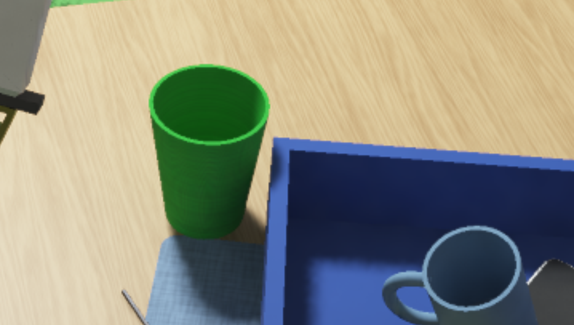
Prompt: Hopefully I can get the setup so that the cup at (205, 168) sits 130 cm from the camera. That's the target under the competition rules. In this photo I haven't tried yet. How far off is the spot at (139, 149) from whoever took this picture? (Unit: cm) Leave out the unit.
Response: 114.4

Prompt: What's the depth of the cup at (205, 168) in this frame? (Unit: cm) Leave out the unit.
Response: 101.4

